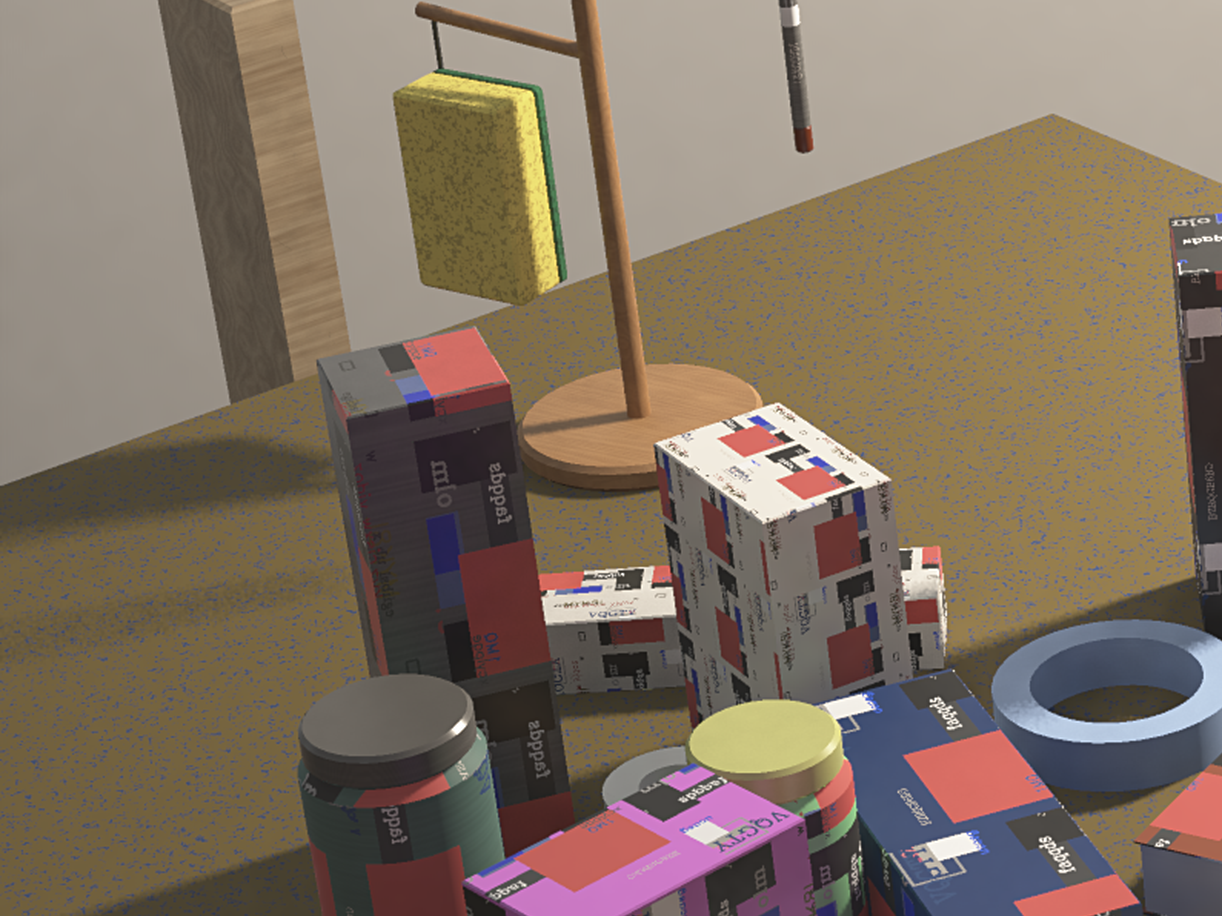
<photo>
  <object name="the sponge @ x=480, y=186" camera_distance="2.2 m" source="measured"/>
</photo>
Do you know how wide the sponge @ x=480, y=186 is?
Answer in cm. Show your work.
Depth = 220.0 cm (given)
Edge pixels: (407, 197), (553, 177)
Span in pixels = √((553 − 407)² + (197 − 177)²) = 147 px
Focal length ≈ 4350 px
Actual span = depth × span in pixels ÷ focal length = 220.0 × 147 ÷ 4350 = 7.4 cm
